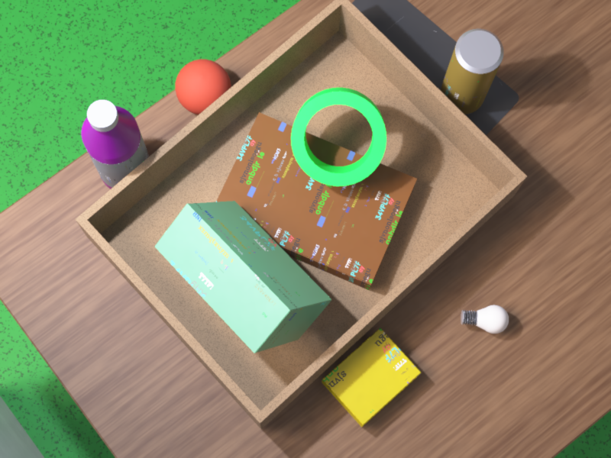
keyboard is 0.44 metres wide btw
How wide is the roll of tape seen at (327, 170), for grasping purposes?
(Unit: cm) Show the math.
Depth ≈ 125.9 cm
Edge pixels: (297, 116), (381, 158)
Apparent size = sqrt((381 - 297)^2 + (158 - 116)^2) = 94 px
Focal length ≈ 1150 px
True size = depth * apparent size / focal length = 125.9 * 94 / 1150 = 10.3 cm
